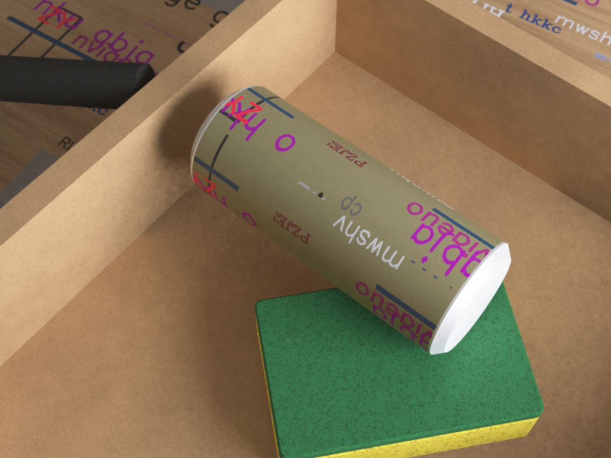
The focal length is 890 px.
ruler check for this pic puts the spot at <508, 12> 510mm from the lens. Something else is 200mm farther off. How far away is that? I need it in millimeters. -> Going by the figure you gave, it's 710mm.
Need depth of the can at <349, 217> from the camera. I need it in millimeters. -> 343mm from the camera.
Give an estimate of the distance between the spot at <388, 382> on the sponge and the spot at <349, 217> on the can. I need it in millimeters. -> 71mm
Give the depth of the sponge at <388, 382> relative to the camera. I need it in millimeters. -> 361mm.
